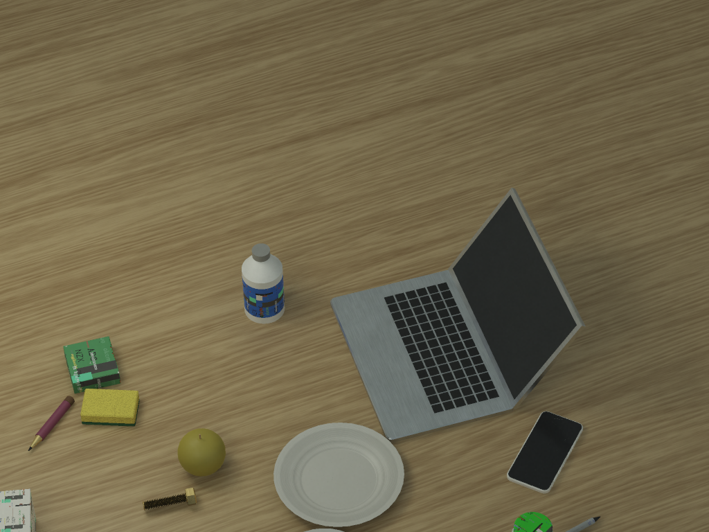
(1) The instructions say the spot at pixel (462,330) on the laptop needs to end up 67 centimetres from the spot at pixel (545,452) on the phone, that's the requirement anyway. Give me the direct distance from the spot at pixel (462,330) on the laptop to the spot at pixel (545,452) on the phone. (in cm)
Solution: around 28 centimetres
